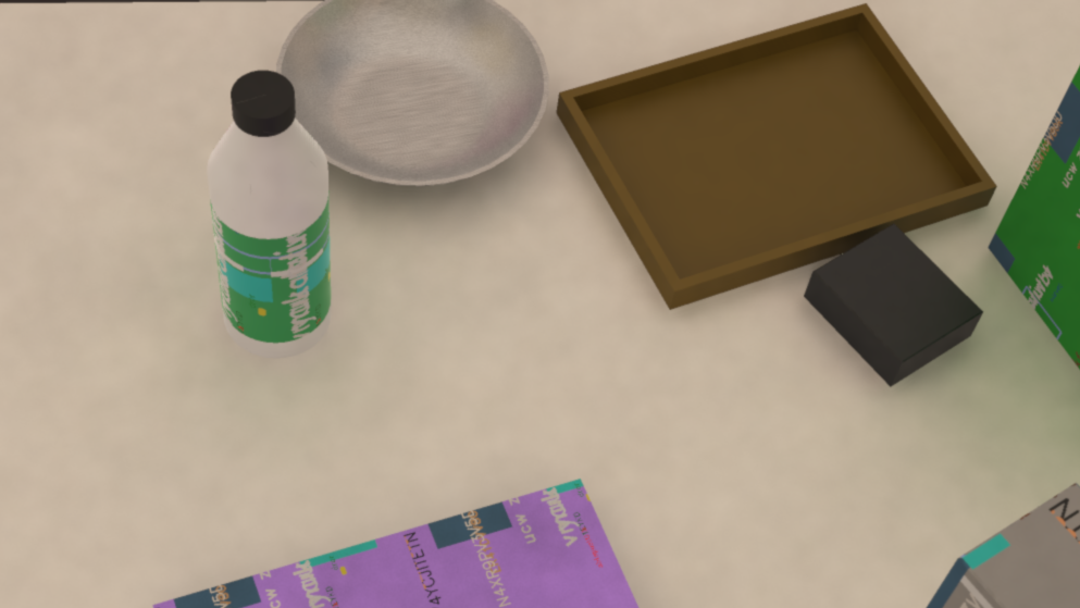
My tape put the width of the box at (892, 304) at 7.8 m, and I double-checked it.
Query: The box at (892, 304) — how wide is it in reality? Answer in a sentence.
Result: It looks closer to 7.8cm, so I'd double-check that 7.8 m.
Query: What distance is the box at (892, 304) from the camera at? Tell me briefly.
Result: 97.6cm from the camera.
